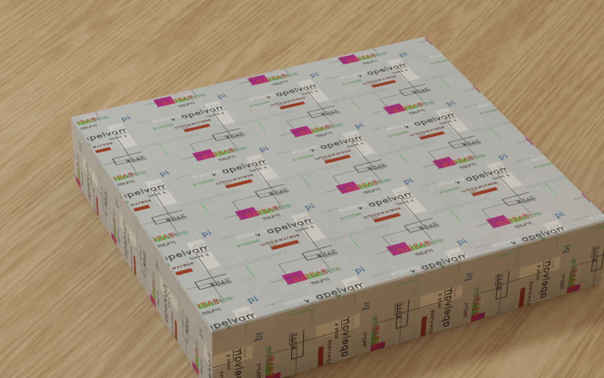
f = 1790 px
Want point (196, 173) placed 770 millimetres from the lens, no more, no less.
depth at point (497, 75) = 1102 millimetres.
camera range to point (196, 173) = 936 millimetres.
